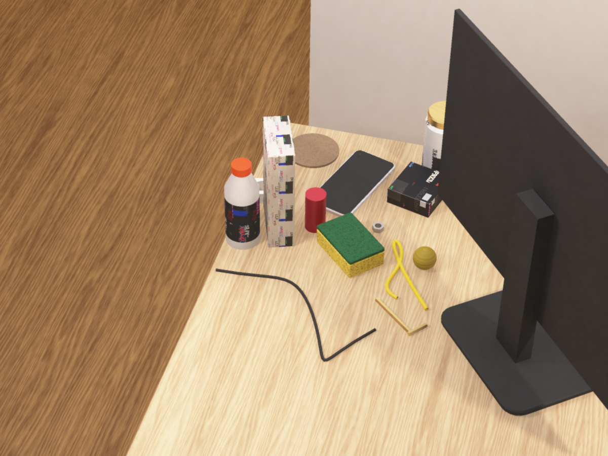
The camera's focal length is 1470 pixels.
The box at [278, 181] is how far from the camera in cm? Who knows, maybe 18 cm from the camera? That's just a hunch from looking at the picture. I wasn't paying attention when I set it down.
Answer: 216 cm.
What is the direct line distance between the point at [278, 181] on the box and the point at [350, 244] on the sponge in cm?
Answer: 15 cm.
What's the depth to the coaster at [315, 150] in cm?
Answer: 242 cm.
